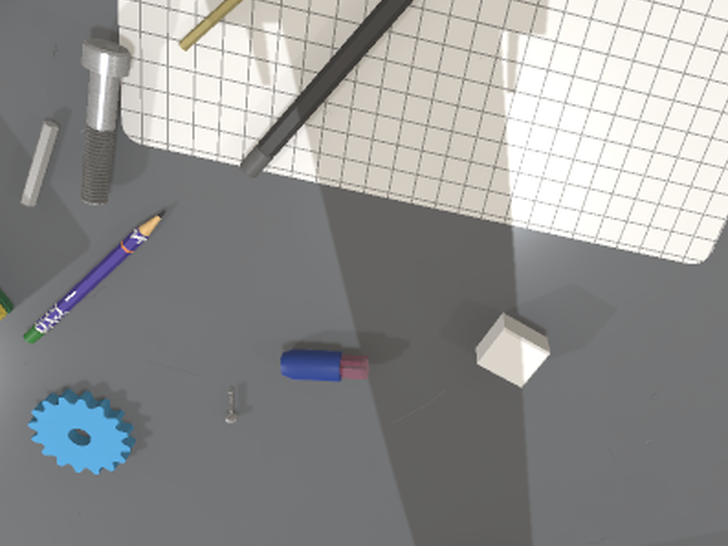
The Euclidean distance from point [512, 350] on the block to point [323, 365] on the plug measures 10cm.
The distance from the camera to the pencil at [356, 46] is 29cm.
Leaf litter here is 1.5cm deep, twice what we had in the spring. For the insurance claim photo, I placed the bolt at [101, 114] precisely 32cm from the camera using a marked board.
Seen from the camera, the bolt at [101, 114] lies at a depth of 32cm.
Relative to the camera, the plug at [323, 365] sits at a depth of 37cm.
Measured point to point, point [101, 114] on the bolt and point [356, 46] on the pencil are 12cm apart.
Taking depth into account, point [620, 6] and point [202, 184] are 21cm apart.
